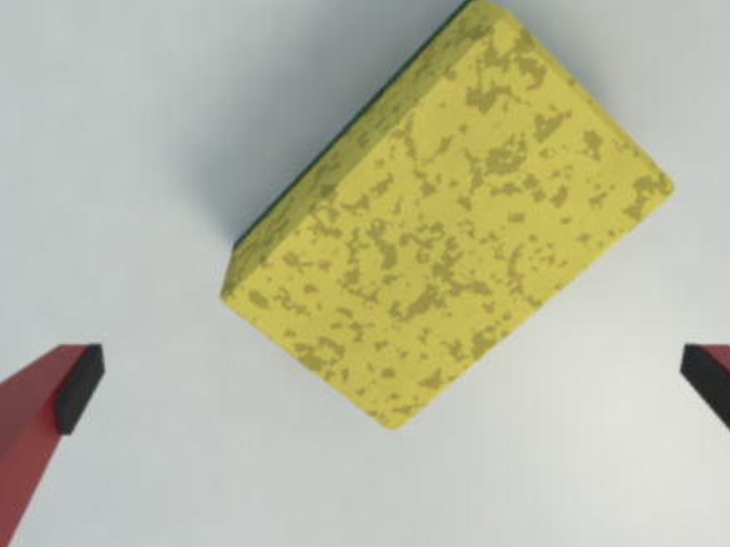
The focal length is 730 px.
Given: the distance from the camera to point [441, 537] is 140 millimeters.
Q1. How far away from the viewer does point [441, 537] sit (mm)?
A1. 140

